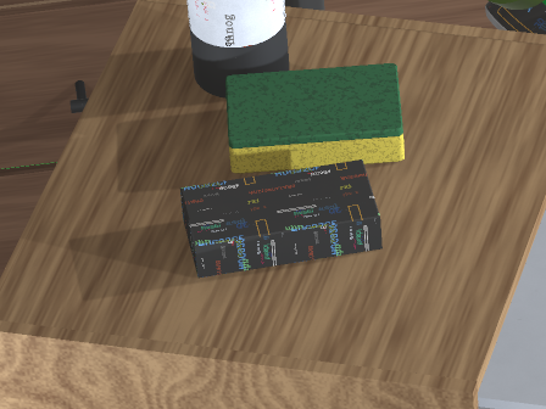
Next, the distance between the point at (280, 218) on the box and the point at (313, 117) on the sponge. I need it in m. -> roughly 0.1 meters
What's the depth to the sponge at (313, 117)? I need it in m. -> roughly 3.01 meters
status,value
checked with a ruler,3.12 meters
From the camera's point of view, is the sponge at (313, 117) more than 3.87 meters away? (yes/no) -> no
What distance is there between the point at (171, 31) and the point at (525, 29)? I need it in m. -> roughly 0.53 meters
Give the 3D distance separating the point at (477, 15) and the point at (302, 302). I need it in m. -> roughly 1.27 meters
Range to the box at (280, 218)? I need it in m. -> roughly 3.04 meters
